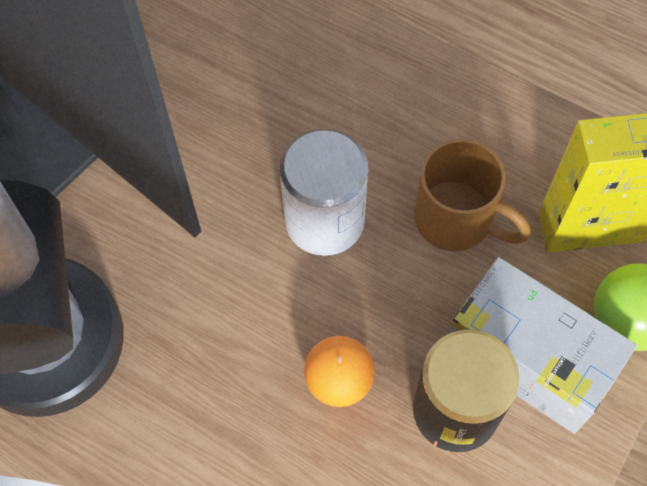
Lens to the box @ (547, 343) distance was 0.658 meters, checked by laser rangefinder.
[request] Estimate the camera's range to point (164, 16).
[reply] 0.837 meters
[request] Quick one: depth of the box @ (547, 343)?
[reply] 0.658 meters
